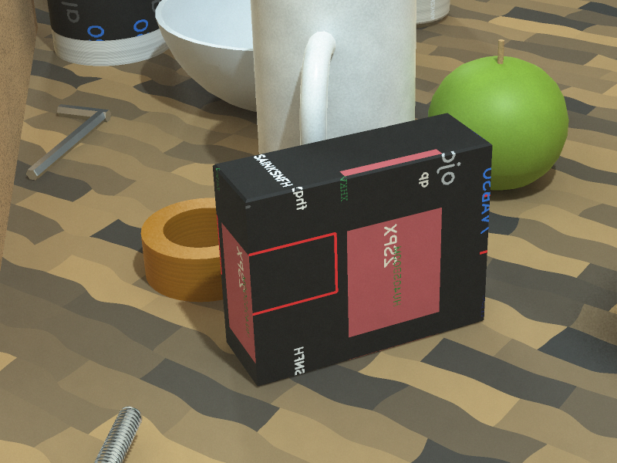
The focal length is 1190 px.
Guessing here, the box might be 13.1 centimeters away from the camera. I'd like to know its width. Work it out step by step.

Depth ≈ 41.5 cm
Edges: (221, 278), (488, 219)
Apparent size = sqrt((488 - 221)^2 + (278 - 219)^2) = 273 px
True size = depth * apparent size / focal length = 41.5 * 273 / 1190 = 9.5 cm
